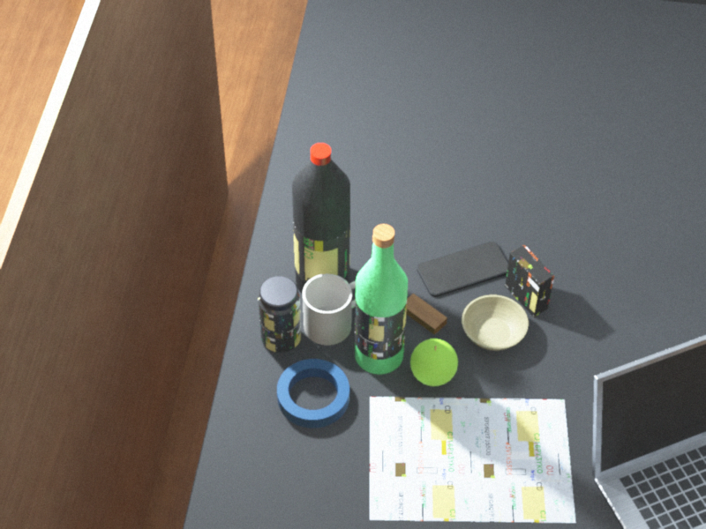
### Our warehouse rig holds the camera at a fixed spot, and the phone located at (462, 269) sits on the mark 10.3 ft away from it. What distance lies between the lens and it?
That's given as 10.3 ft.

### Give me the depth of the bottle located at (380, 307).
The depth is 9.2 ft.

